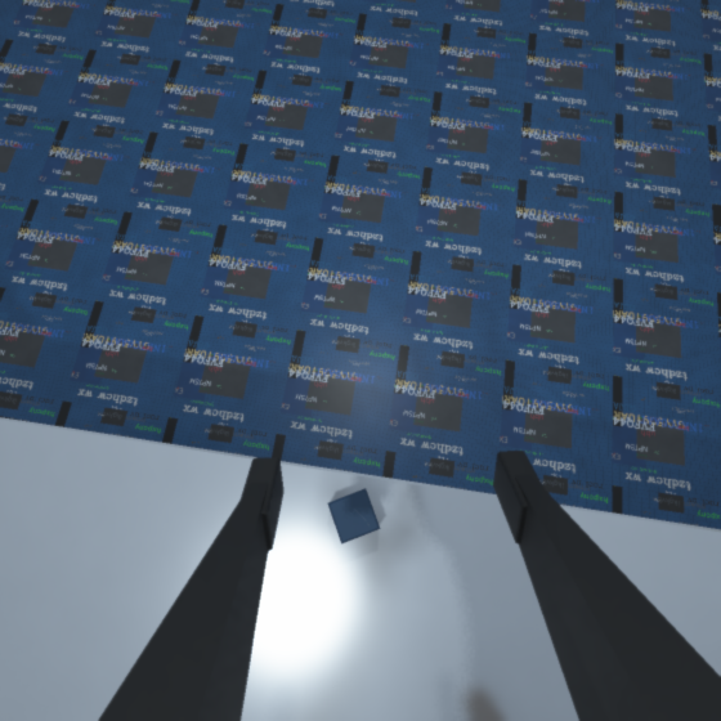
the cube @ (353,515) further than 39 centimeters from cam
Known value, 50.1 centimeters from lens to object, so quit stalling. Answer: yes
